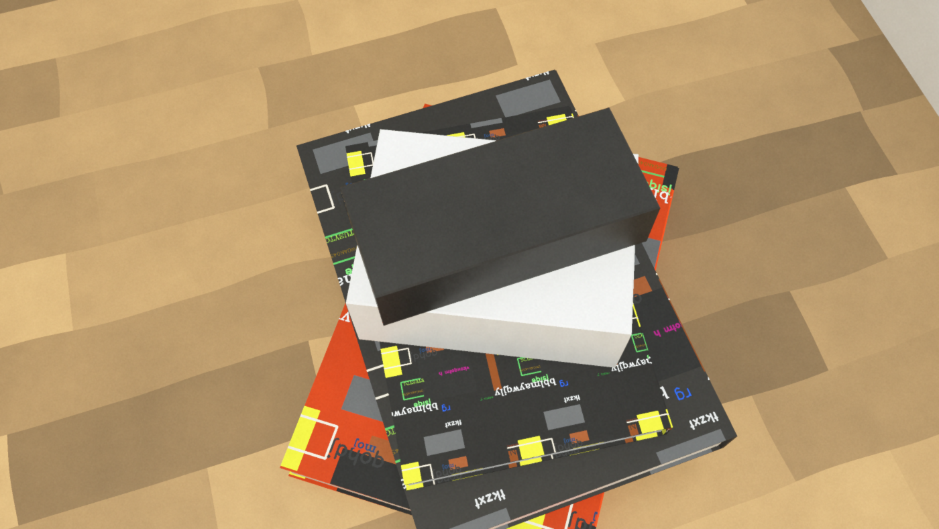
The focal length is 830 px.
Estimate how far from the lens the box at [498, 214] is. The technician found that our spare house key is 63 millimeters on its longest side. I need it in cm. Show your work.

True span ≈ 12.9 cm
Edge pixels: (361, 256), (639, 167)
Span in the image = √((639 − 361)² + (256 − 167)²) = 292 px
Depth = focal length × true span ÷ span in the image = 830 × 12.9 ÷ 292 = 36.7 cm
